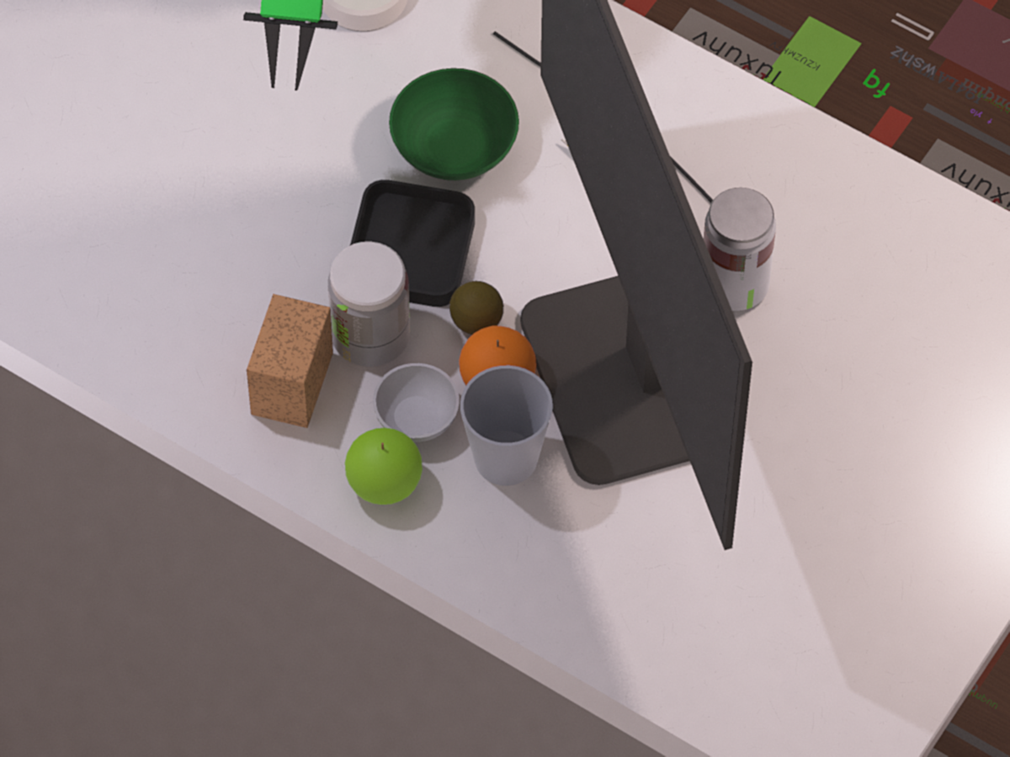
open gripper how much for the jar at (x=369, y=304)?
8 centimetres
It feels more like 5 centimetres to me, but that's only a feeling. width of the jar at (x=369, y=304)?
8 centimetres
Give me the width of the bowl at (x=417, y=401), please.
8 centimetres
